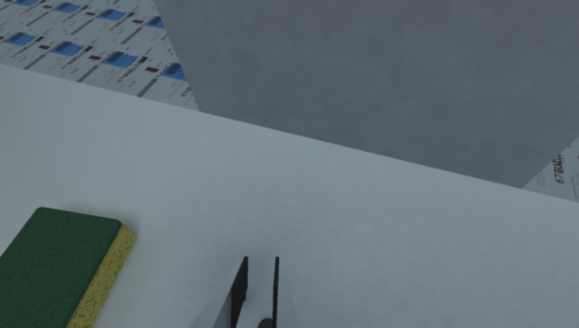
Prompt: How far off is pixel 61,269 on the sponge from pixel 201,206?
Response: roughly 9.9 cm

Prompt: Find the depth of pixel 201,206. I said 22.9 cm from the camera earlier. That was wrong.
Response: roughly 25 cm

